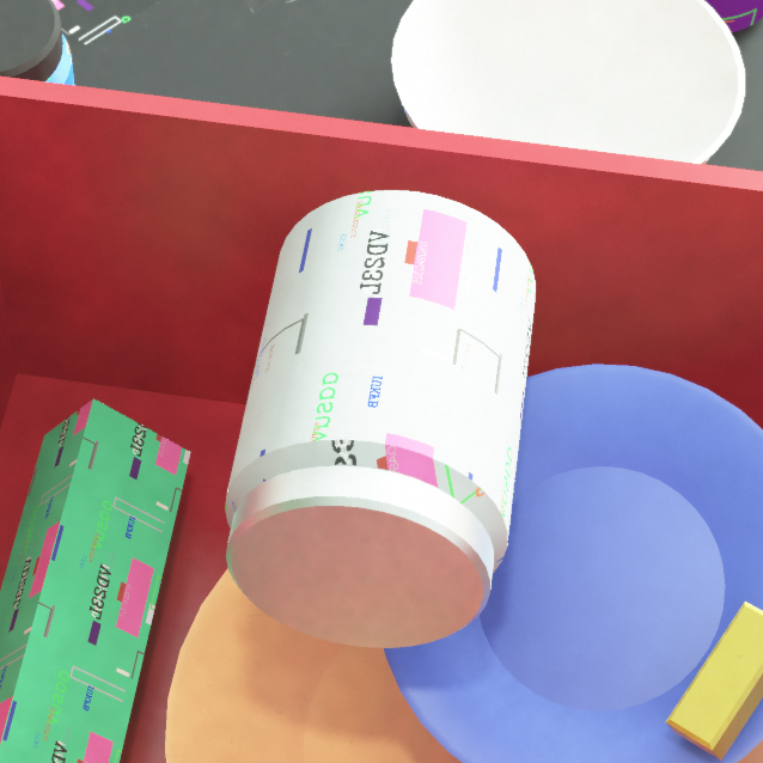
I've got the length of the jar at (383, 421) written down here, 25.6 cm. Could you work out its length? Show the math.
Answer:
True size = 25.6 cm (your figure)
There's nothing to calculate: the length is 25.6 cm.
